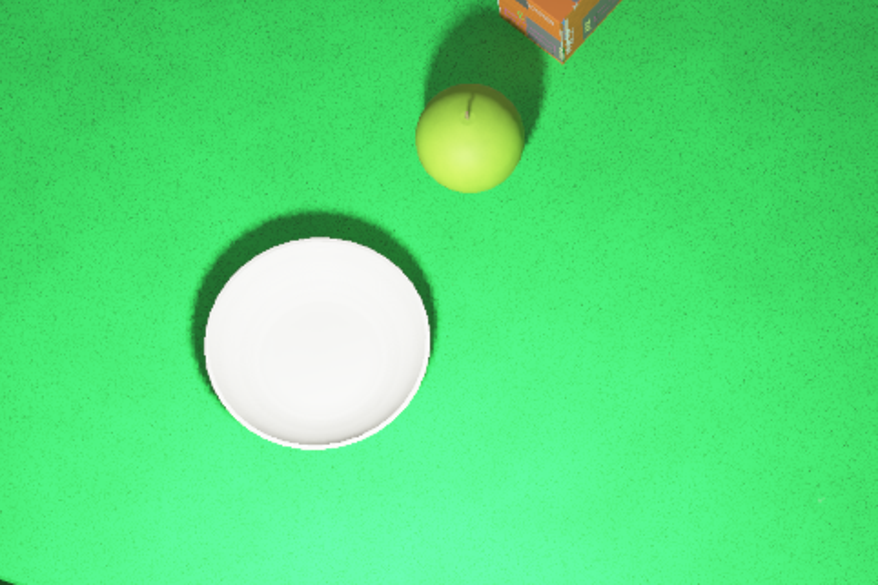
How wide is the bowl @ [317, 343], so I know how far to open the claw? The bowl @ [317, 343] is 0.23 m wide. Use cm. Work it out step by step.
Real size ≈ 23.0 cm (given)
There's nothing to calculate: the width is 23.0 cm.
